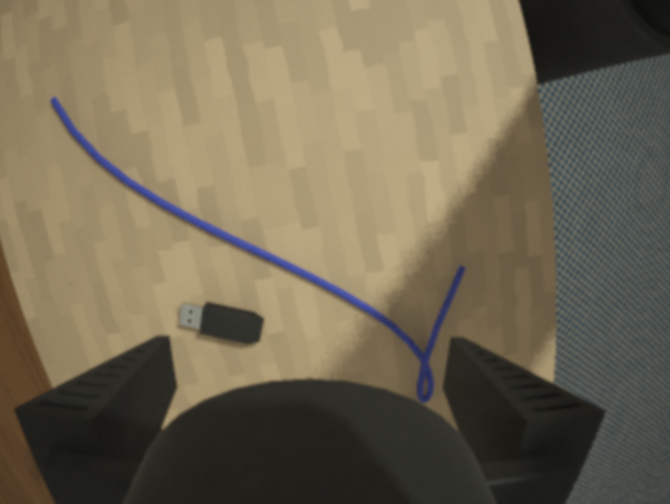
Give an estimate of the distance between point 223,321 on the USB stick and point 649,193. roughly 142.7cm
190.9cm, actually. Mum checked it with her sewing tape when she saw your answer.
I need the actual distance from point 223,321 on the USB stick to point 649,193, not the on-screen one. 190.9cm
